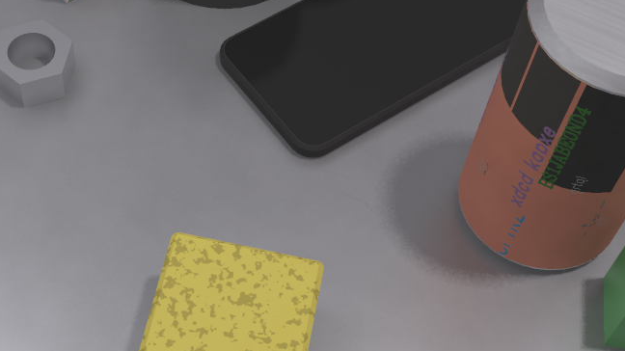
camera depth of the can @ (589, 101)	15 inches
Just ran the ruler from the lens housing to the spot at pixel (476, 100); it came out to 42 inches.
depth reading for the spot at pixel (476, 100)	42 inches
